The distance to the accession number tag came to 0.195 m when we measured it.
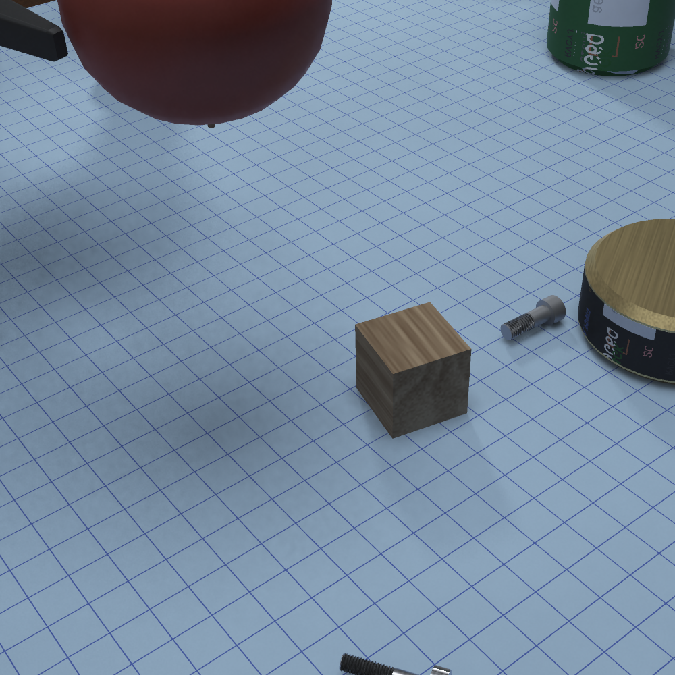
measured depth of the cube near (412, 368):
0.411 m
